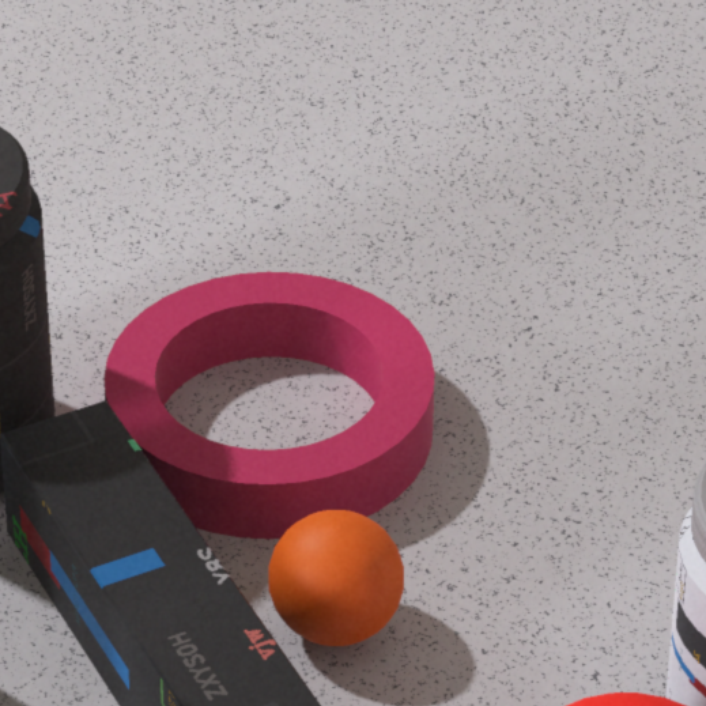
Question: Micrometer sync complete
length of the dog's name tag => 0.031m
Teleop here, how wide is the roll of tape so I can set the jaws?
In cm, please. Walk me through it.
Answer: Depth ≈ 124.4 cm
Opposite edges: (110, 405), (433, 405)
Size in pixels = 433 - 110 = 323 px
Focal length ≈ 3770 px
Actual size = depth * size in pixels / focal length = 124.4 * 323 / 3770 = 10.7 cm
